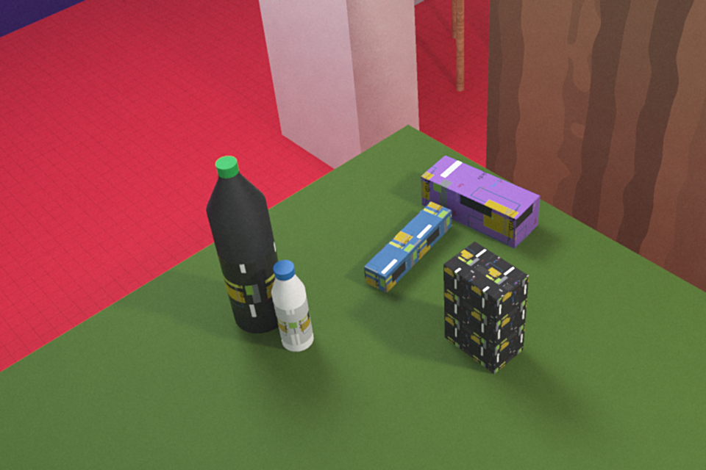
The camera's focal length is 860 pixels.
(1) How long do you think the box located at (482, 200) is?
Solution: 0.21 m
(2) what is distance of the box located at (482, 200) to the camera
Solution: 1.46 m
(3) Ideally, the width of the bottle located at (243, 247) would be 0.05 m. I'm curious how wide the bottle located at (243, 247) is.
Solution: 0.09 m
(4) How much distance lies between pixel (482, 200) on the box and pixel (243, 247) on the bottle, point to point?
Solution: 0.44 m
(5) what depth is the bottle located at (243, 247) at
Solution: 1.24 m
